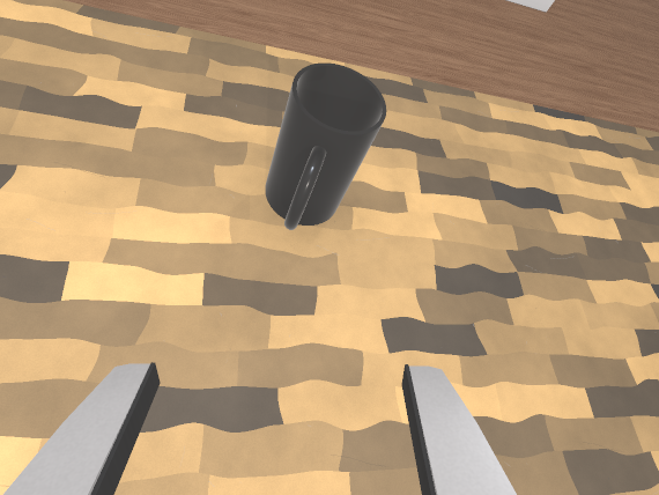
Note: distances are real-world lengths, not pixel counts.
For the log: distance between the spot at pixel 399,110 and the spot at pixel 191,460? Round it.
39 cm
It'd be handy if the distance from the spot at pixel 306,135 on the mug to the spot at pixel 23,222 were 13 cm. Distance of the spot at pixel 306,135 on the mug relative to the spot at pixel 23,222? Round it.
21 cm
